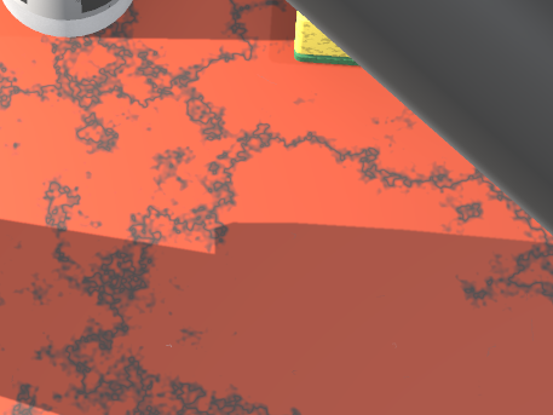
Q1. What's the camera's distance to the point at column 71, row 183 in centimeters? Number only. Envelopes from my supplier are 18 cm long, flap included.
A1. 145.9

